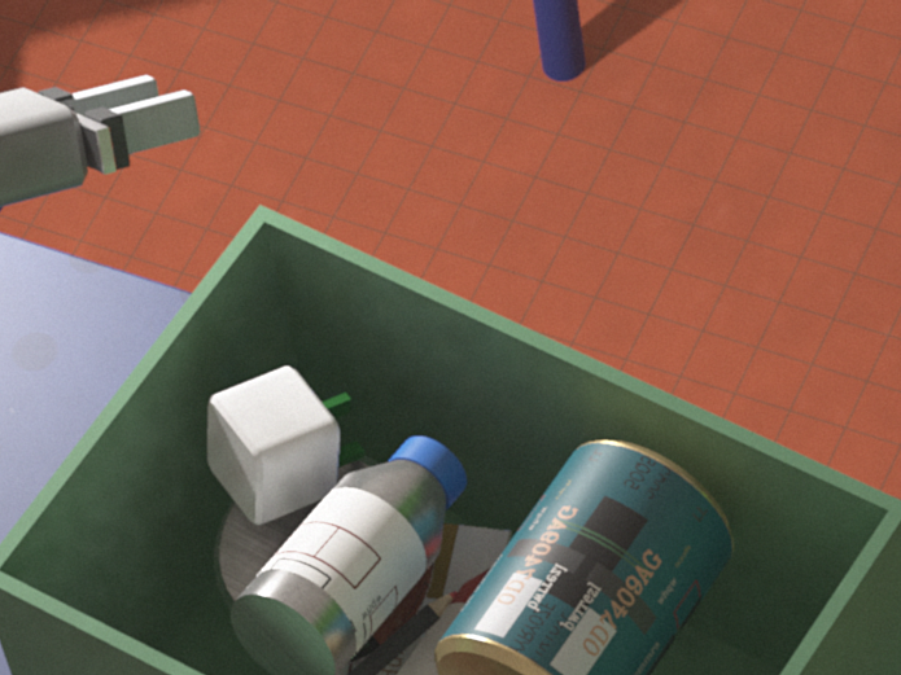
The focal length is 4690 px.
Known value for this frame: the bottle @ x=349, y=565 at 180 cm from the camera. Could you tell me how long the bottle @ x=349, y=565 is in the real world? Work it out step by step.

Distance from the camera: about 180.0 cm (as stated)
Endpoints: (262, 665), (447, 450)
Size in pixels = sqrt((447 - 262)^2 + (665 - 450)^2) = 284 px
Physical size = distance from the camera * size in pixels / focal length = 180.0 * 284 / 4690 = 10.9 cm
